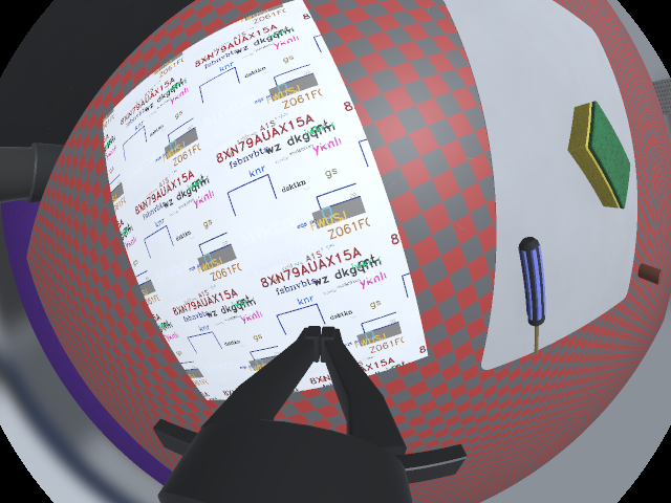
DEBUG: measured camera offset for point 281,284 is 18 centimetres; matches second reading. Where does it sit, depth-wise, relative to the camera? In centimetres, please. It's 18 centimetres.
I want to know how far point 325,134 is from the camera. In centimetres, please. Depth: 16 centimetres.
